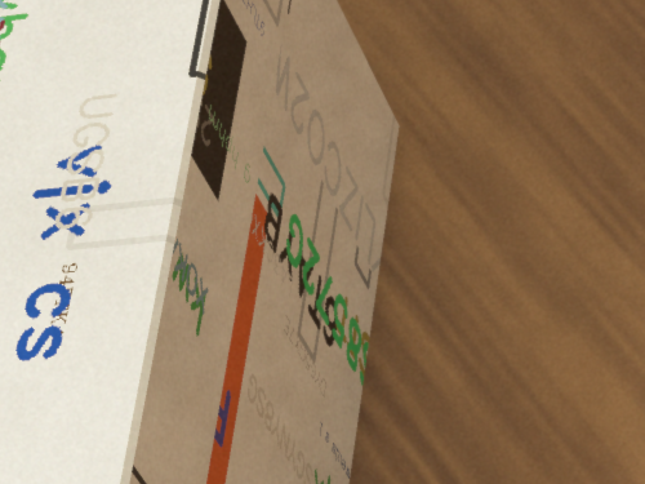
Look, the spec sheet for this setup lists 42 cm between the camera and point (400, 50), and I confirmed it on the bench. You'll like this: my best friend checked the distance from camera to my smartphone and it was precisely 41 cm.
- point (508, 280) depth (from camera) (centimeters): 39
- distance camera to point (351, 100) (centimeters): 39.3
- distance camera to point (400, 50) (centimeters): 42
